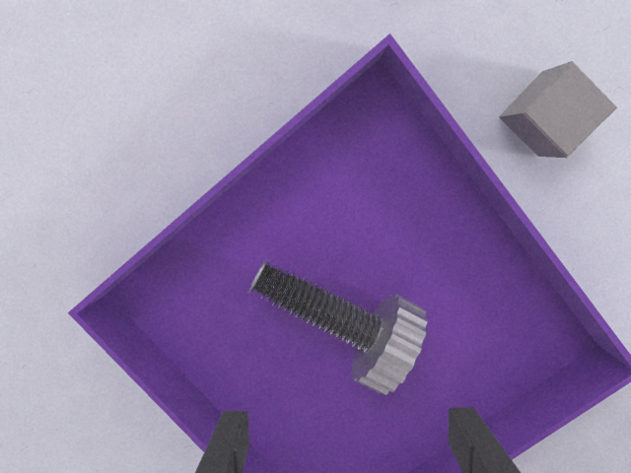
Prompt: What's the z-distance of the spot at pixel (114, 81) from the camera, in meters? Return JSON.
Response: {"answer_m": 0.227}

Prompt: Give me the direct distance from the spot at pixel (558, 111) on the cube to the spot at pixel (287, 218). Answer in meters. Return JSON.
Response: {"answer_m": 0.137}

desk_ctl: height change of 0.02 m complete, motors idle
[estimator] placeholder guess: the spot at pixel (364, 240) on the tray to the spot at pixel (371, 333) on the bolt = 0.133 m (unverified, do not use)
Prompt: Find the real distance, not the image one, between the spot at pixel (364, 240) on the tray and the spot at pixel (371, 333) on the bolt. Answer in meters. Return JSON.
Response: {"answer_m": 0.05}

